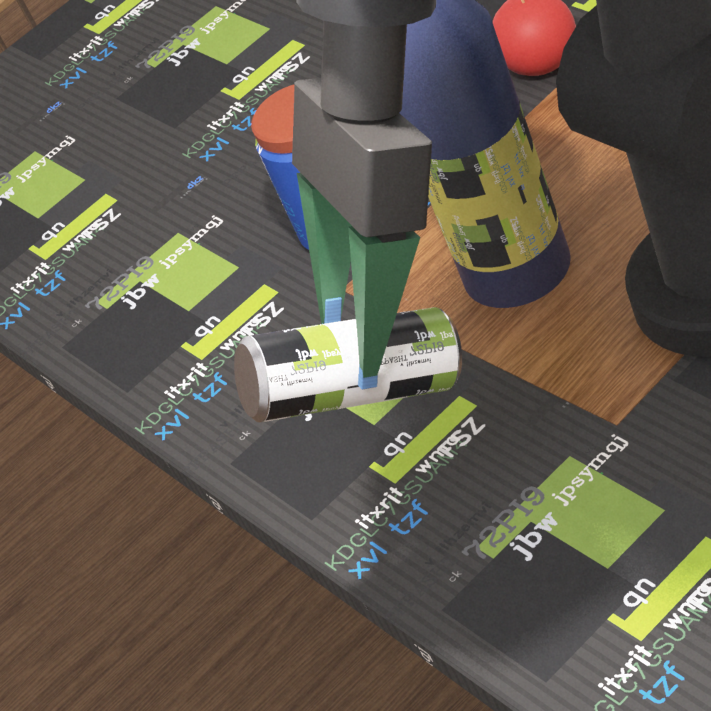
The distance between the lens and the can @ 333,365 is 112.9 cm.
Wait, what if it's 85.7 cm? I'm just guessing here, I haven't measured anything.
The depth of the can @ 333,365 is 112.9 cm.
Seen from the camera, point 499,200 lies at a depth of 138.5 cm.
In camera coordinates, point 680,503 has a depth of 127.5 cm.
